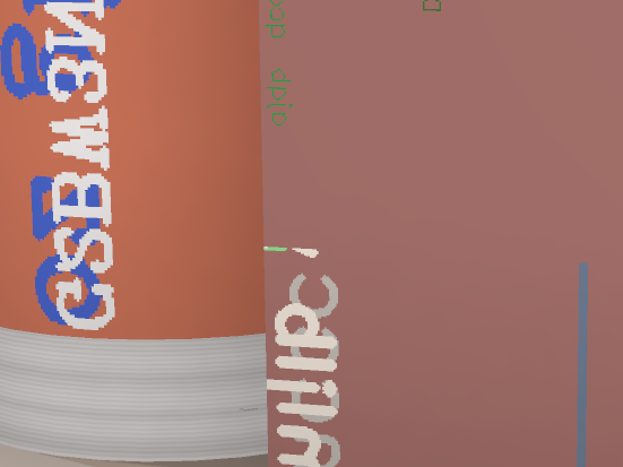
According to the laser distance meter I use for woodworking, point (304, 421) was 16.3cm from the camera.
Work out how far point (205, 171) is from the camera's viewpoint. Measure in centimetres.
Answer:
19.1cm.
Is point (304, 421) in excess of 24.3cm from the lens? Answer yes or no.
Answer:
No.
